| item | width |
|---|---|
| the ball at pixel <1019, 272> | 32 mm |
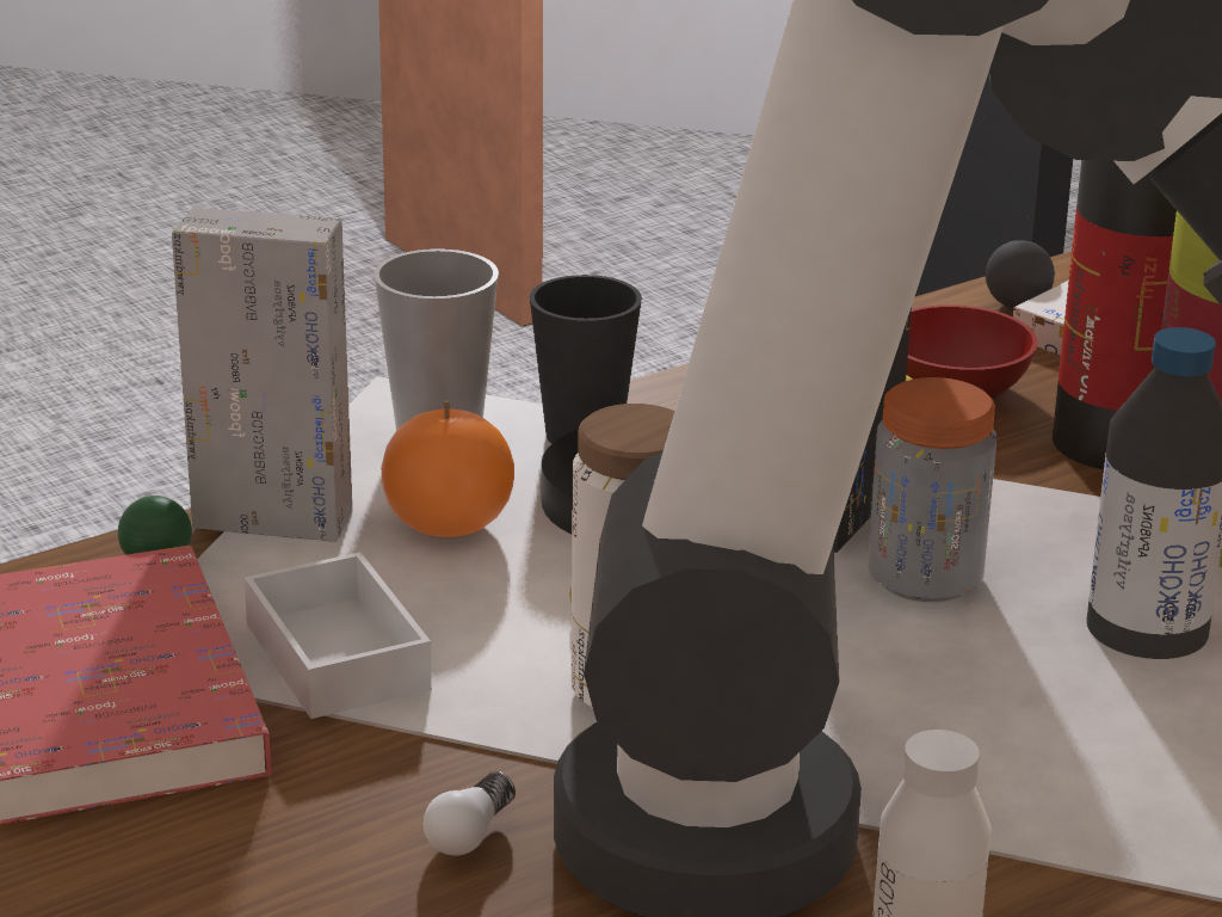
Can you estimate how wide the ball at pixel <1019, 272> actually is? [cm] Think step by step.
True size ~ 3.2 cm (your figure)
So the width is 3.2 cm.
